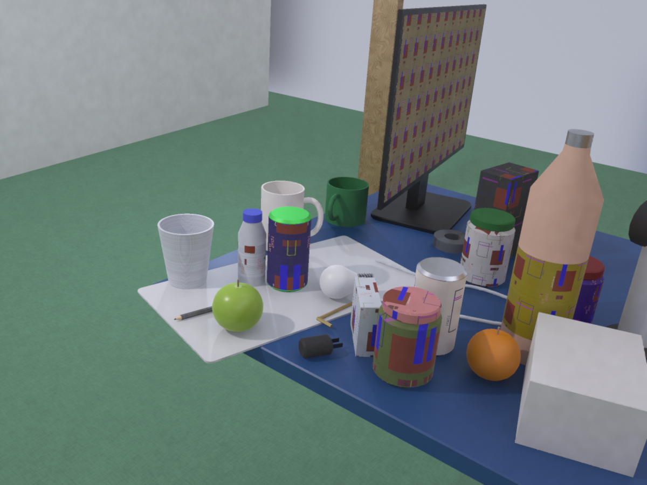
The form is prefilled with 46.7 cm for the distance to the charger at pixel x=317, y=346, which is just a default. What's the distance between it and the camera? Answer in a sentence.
I'd estimate 80.1 cm.
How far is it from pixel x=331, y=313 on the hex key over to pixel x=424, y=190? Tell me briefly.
52.5 cm
